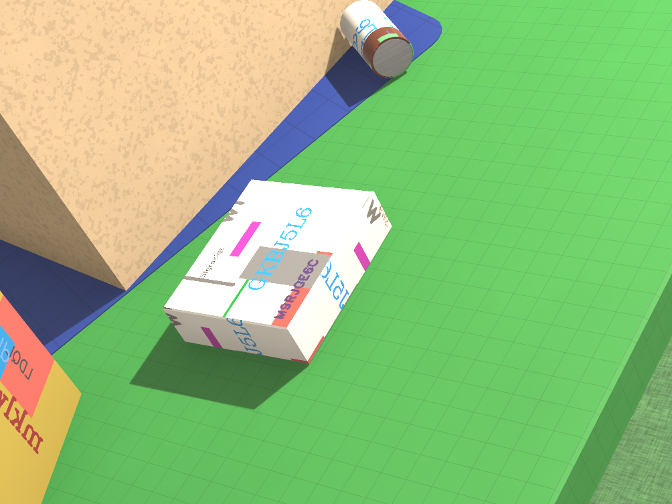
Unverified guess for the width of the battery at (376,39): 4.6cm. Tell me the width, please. 2.5cm
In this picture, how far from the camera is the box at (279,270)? 72.7cm
